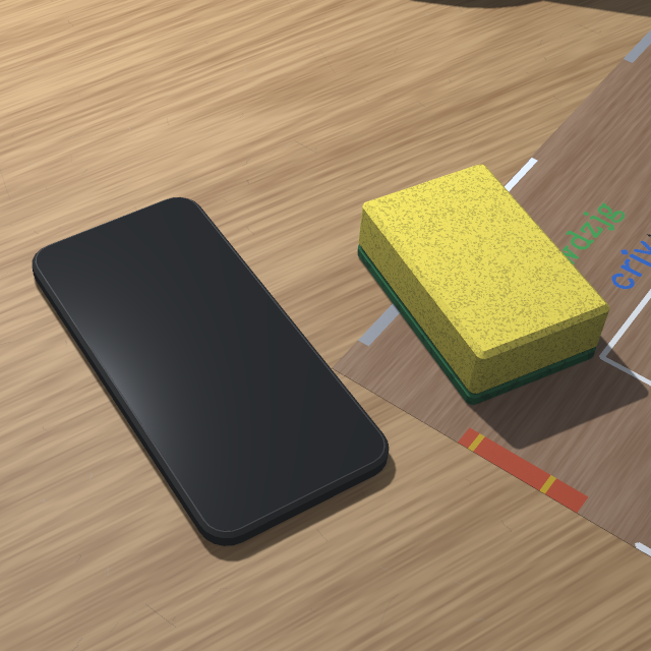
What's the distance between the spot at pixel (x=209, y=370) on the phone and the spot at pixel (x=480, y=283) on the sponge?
roughly 10.6 centimeters
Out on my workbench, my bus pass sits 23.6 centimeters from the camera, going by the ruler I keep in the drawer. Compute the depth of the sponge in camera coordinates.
roughly 47.3 centimeters
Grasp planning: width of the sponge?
roughly 6.3 centimeters
